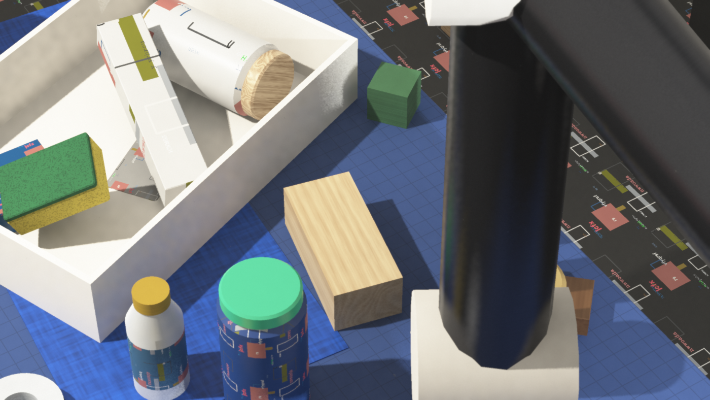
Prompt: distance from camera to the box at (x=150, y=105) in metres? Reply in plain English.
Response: About 1.57 meters from the camera.

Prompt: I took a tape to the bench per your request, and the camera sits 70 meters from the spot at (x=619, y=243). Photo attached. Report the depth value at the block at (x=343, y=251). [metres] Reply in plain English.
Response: I'd estimate 1.47 meters.

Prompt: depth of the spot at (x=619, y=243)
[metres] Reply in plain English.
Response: I think there's been a mix-up: it looks like 2.82 meters, not 70 meters.

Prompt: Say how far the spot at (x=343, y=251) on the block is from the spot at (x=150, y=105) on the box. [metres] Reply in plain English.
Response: They're about 0.24 meters apart.

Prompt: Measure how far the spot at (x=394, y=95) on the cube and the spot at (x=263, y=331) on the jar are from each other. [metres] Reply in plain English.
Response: I get 0.39 meters.

